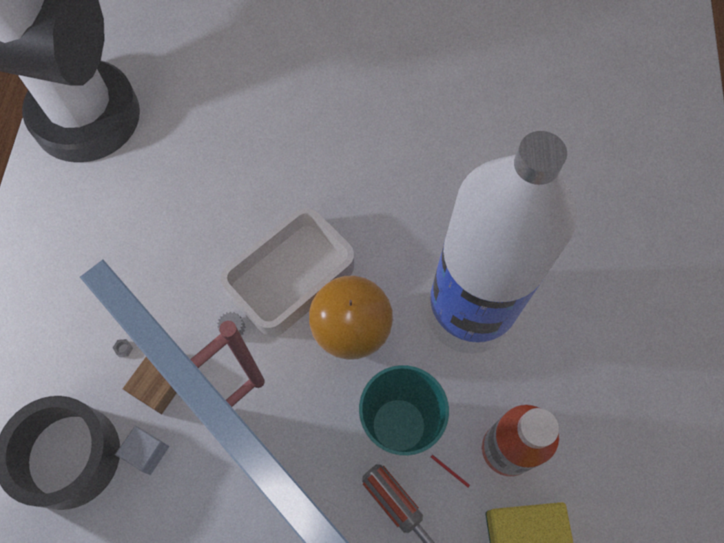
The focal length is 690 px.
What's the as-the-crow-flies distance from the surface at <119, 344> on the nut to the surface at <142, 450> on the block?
12cm
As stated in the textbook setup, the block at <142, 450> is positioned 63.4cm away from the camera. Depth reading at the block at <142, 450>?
63.4cm
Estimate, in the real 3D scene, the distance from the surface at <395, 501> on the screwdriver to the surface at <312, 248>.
27.4cm
